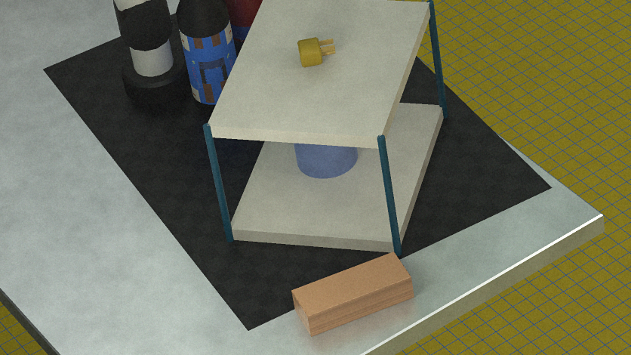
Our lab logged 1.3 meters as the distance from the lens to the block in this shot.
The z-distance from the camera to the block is 1.3 meters.
